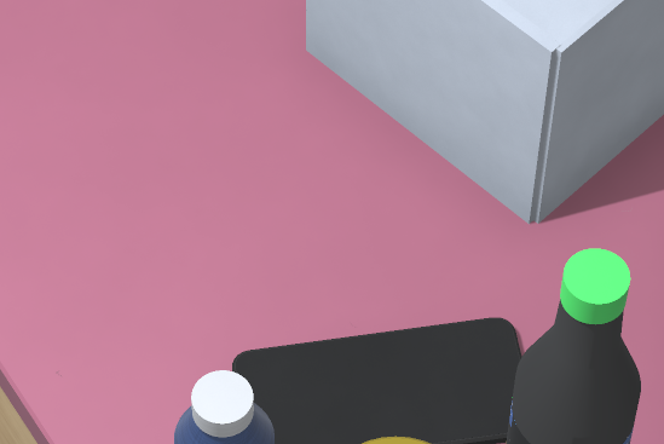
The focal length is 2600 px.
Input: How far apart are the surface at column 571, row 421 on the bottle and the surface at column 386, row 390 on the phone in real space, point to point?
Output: 0.19 m
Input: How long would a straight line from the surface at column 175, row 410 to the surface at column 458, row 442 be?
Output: 0.15 m
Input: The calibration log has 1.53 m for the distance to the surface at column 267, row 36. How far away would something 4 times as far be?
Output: 6.12 m
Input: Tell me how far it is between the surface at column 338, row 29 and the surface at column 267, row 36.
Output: 0.06 m
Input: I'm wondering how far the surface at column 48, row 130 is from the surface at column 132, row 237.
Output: 0.09 m
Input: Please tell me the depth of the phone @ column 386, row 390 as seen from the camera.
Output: 1.38 m
